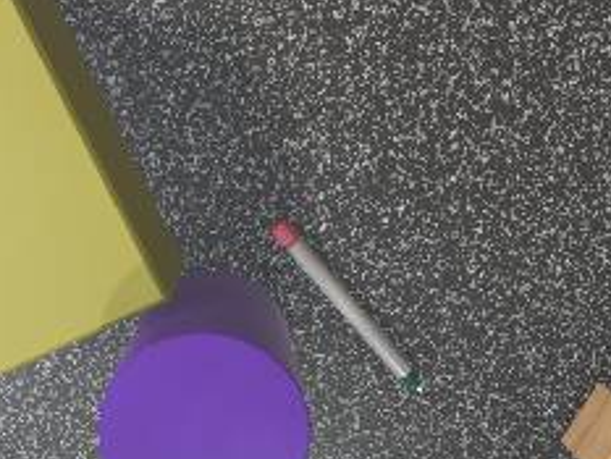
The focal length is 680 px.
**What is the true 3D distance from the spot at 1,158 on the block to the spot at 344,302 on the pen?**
13 cm.

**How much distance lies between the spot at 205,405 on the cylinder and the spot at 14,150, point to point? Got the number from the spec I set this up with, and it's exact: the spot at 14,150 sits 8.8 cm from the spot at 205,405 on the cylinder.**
8.8 cm.

